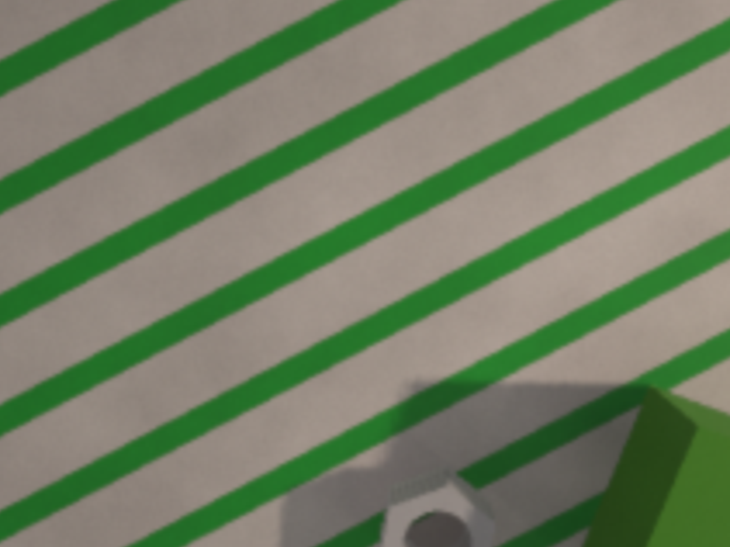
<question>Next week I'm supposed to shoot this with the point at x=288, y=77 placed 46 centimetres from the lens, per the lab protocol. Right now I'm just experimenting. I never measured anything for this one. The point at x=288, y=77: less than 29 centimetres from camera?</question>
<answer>Yep.</answer>
